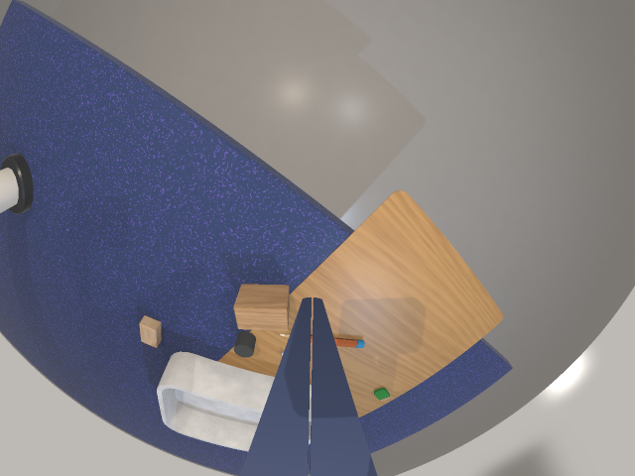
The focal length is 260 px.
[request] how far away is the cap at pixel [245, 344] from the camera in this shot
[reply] 283 millimetres
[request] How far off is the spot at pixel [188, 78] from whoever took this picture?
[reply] 830 millimetres
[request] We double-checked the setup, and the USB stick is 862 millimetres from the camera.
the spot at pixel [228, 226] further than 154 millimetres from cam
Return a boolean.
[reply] true
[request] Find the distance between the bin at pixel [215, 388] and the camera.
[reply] 289 millimetres
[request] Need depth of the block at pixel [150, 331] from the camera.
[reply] 278 millimetres
